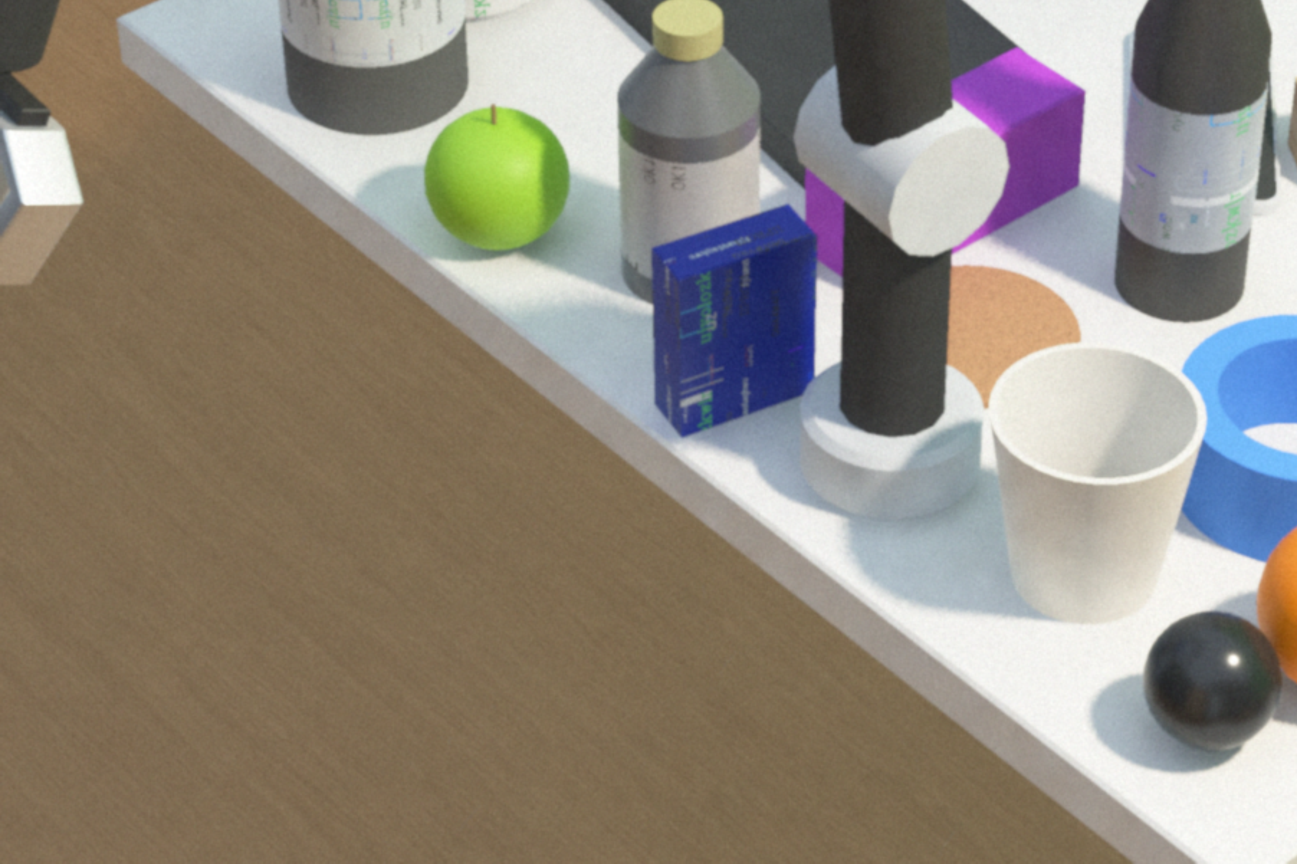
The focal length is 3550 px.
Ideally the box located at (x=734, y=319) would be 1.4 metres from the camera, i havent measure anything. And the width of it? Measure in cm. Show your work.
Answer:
Distance from the camera ≈ 151.6 cm
Edges: (652, 322), (815, 319)
Apparent span = √((815 - 652)² + (322 - 319)²) = 163 px
Real span = distance from the camera · apparent span / focal length = 151.6 · 163 / 3550 = 7.0 cm
